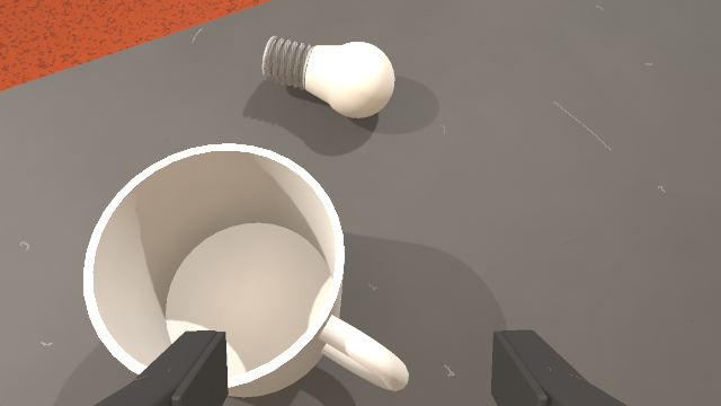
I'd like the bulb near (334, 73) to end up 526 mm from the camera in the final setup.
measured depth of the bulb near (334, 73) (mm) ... 255
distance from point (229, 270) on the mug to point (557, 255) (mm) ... 176
